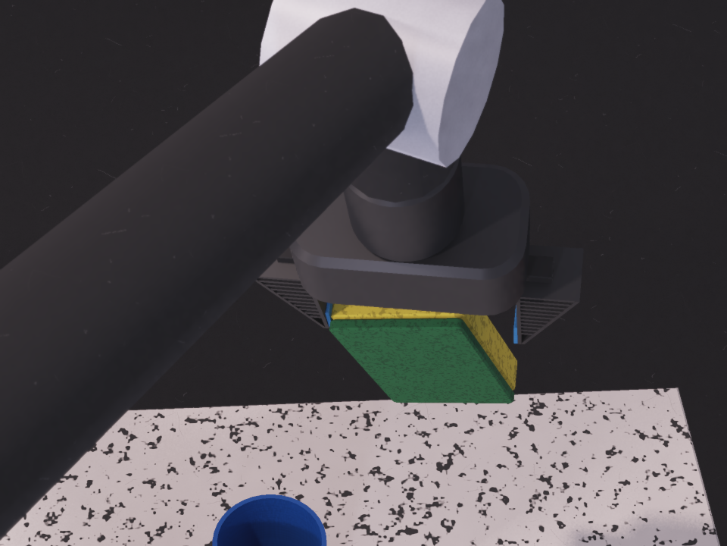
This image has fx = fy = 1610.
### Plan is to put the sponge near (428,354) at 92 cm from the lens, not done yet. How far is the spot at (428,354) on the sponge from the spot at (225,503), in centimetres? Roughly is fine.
About 41 cm

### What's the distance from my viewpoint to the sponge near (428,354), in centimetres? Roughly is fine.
About 81 cm

